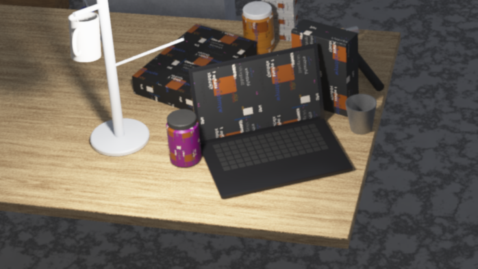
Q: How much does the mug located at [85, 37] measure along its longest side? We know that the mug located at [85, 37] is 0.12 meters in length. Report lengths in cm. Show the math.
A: True size = 12.0 cm (as stated)
No estimate is needed, so the answer is 12.0 cm.
